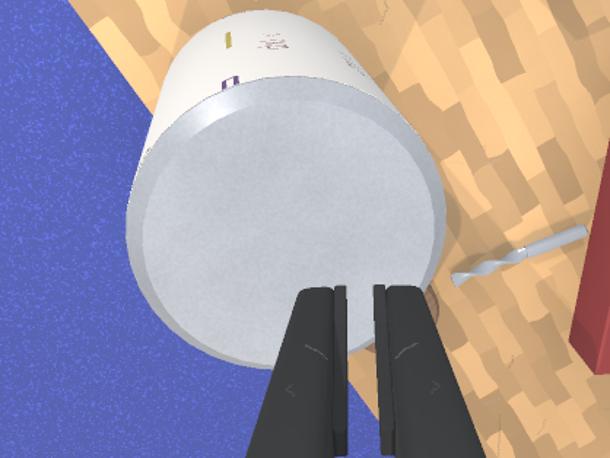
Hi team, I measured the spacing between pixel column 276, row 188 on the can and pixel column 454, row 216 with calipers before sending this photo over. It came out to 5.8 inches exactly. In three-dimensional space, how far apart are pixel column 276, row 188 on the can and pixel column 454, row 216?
5.8 inches

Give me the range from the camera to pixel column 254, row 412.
Approx. 12.8 inches

